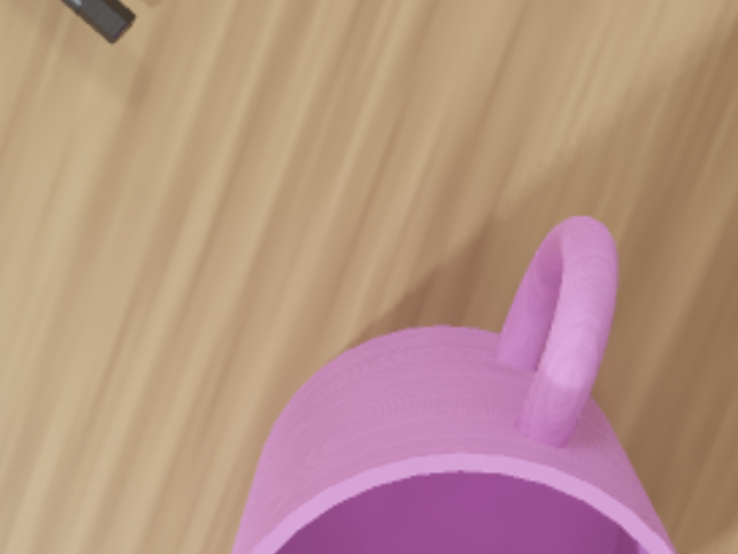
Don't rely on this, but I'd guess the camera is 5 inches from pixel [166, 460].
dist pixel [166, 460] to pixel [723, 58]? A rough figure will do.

The straight-line distance between pixel [166, 460] and pixel [723, 58] is 6 inches.

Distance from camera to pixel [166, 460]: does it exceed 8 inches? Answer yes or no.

Yes.

